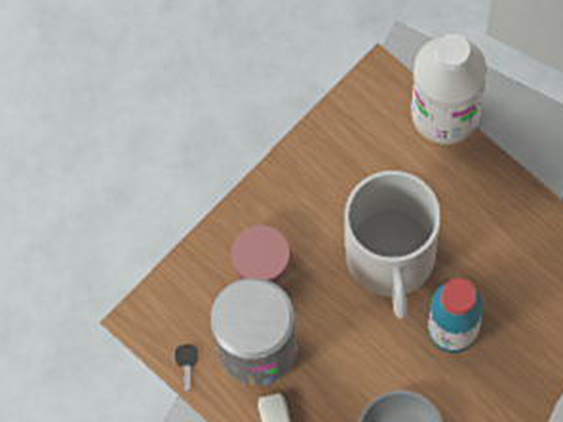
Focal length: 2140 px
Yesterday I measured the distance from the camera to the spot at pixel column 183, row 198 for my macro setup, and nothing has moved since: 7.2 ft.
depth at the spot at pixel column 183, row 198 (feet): 7.2
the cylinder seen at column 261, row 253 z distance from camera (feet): 5.3
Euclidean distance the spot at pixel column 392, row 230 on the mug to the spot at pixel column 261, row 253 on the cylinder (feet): 0.3
